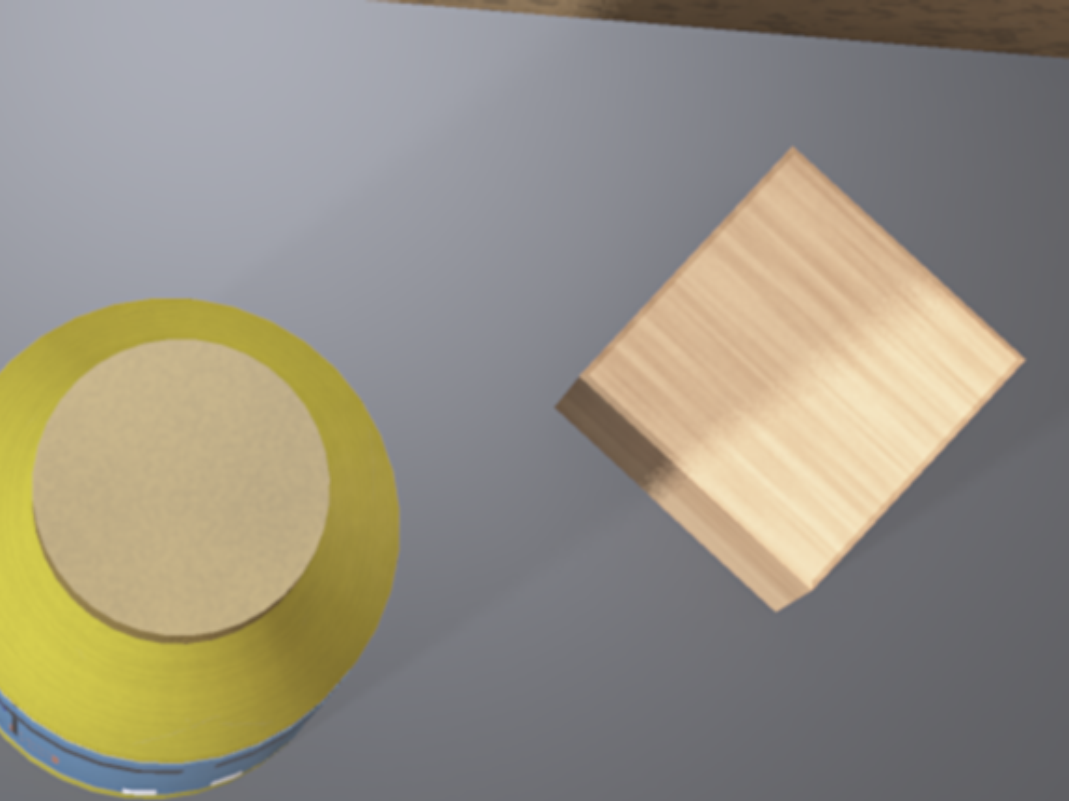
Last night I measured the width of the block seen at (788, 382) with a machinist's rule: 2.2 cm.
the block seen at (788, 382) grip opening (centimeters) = 2.2
